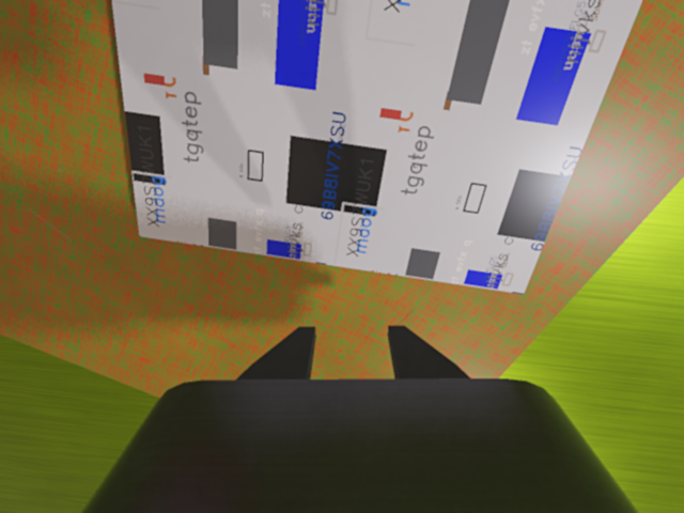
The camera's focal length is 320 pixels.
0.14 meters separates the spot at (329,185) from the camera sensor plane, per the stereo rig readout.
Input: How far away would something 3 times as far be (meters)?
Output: That comes to 0.42 meters.
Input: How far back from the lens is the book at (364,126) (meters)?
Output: The camera is 0.13 meters from the book at (364,126).
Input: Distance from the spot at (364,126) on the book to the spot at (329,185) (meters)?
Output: Straight line: 0.028 meters.
